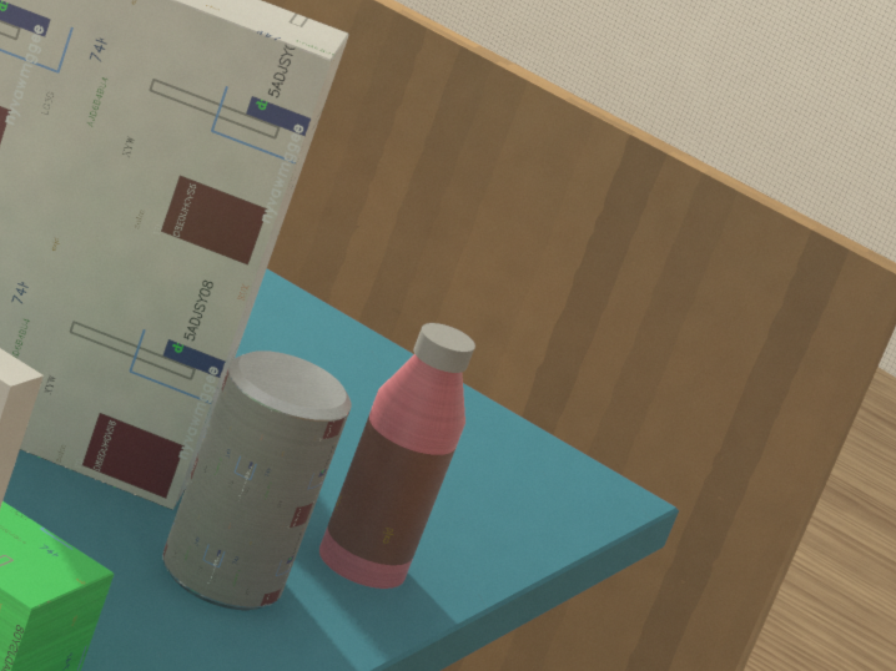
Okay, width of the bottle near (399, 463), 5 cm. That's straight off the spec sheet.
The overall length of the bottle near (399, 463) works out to 15 cm.
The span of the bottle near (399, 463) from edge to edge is 5 cm.
